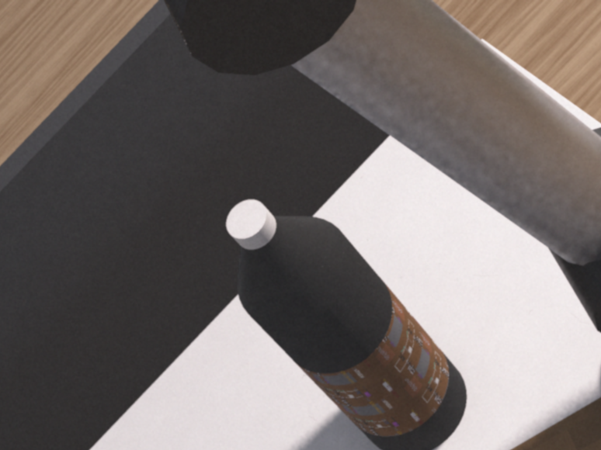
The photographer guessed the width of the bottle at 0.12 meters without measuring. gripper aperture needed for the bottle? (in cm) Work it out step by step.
Depth ≈ 168.6 cm
Edges: (297, 364), (384, 282)
Span in pixels = sqrt((384 - 297)^2 + (364 - 282)^2) = 120 px
Focal length ≈ 2350 px
Actual span = depth * span in pixels / focal length = 168.6 * 120 / 2350 = 8.6 cm
